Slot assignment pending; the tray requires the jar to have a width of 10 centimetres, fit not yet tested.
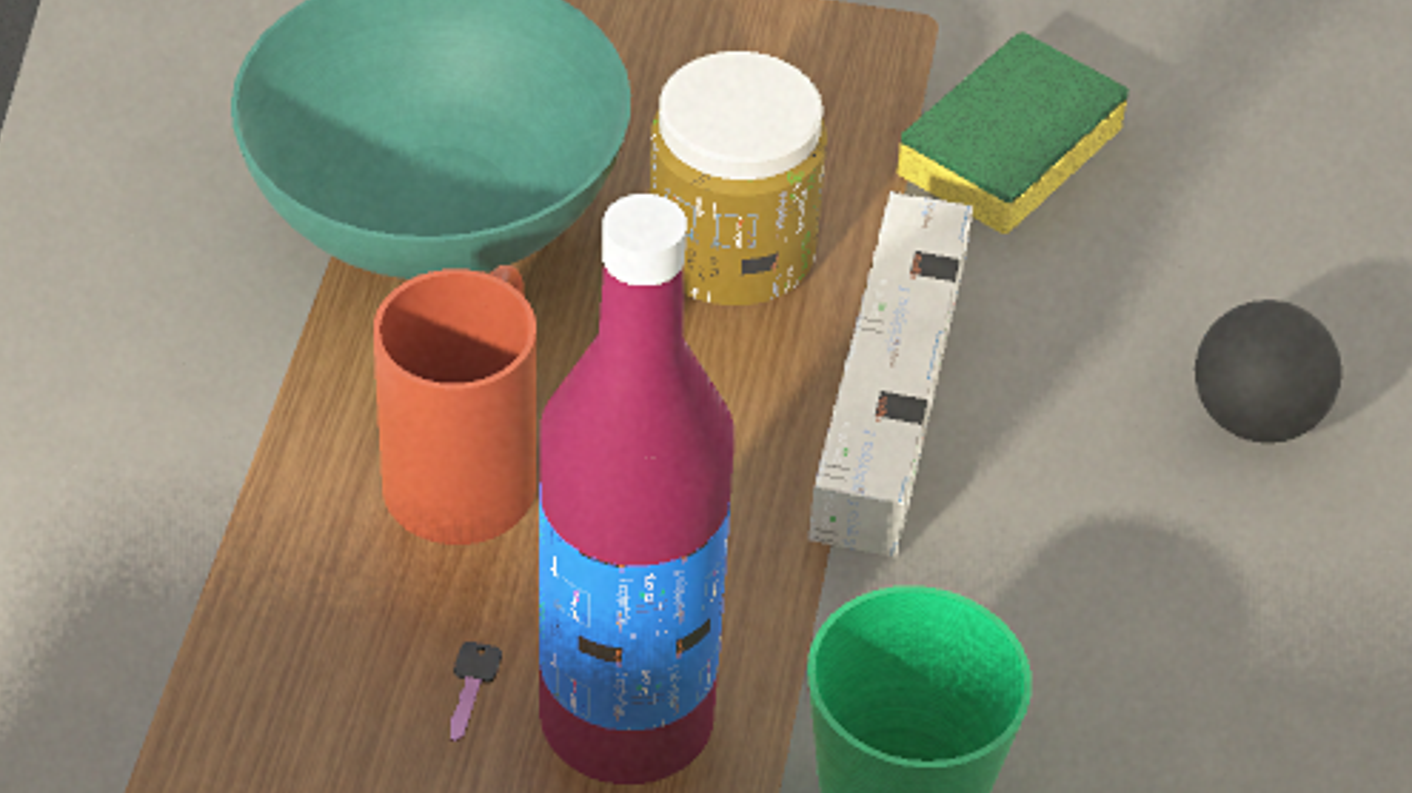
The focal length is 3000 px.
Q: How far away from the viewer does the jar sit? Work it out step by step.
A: Physical size ≈ 8.1 cm
Edge pixels: (651, 178), (822, 178)
Apparent size = 822 - 651 = 171 px
Depth = focal length * physical size / apparent size = 3000 * 8.1 / 171 = 142.1 cm
